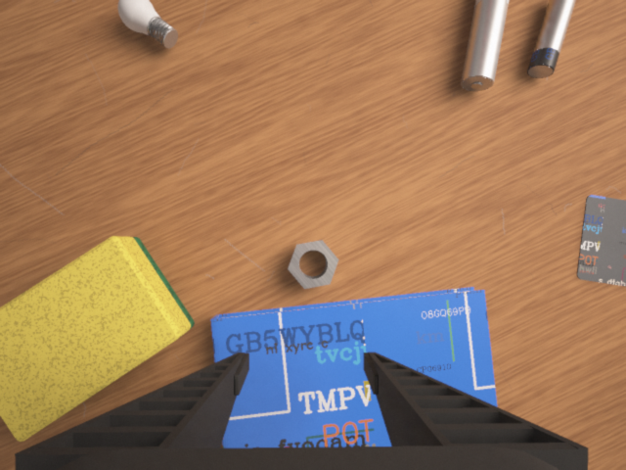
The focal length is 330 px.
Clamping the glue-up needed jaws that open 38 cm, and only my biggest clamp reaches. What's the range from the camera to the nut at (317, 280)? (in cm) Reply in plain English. Estimated at 18.8 cm.
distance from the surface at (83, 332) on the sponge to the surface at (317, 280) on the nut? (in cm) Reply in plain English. That's roughly 12.5 cm.
